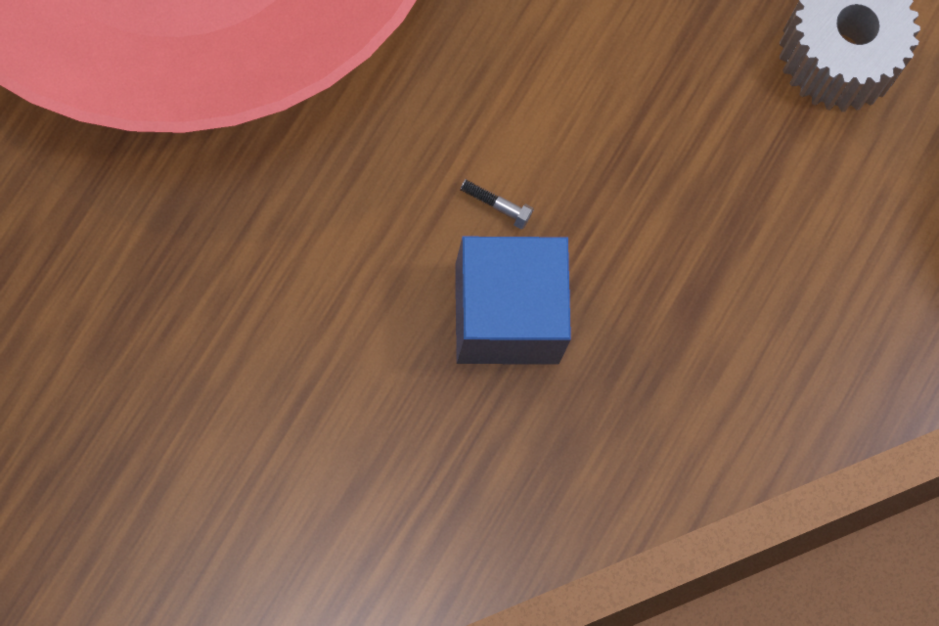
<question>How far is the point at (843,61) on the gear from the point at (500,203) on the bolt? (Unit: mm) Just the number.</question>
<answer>103</answer>
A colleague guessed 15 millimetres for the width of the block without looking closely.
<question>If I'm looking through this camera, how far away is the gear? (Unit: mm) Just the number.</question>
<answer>651</answer>
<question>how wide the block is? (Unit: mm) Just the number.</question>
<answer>30</answer>
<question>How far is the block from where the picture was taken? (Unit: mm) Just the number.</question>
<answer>621</answer>
